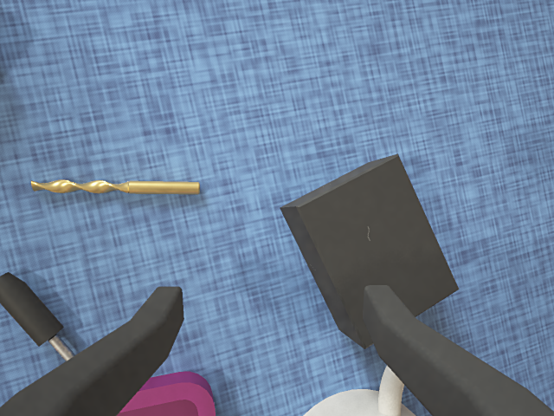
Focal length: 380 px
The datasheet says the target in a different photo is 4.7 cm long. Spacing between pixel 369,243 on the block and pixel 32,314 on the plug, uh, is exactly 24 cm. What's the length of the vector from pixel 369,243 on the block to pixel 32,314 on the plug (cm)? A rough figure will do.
24
